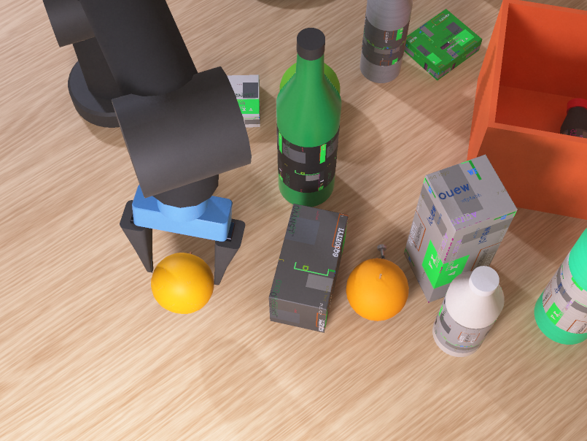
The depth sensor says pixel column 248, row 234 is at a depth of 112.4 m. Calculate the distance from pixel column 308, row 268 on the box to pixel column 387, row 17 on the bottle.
35 centimeters
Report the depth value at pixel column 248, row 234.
That 112.4 m doesn't fit this picture. I'd estimate 112.4 centimeters.
